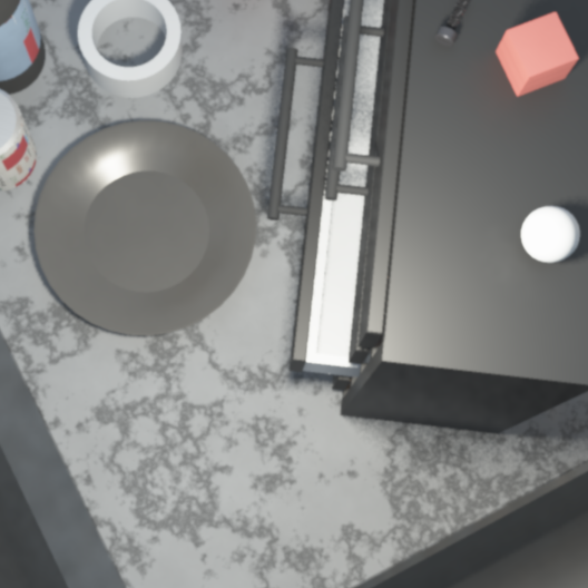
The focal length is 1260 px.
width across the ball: 0.038 m
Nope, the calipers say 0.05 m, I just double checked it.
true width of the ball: 0.05 m
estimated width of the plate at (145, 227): 0.29 m
